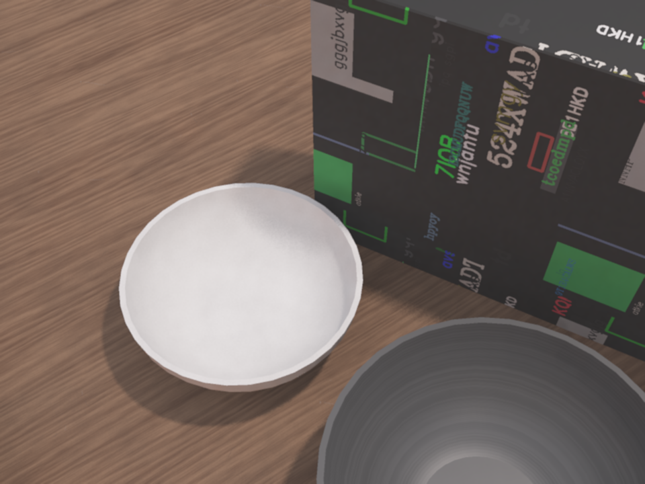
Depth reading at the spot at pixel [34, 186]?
54 cm
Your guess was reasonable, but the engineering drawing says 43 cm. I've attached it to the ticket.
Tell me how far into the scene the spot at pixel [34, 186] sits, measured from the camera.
43 cm
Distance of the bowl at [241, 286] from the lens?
39 cm
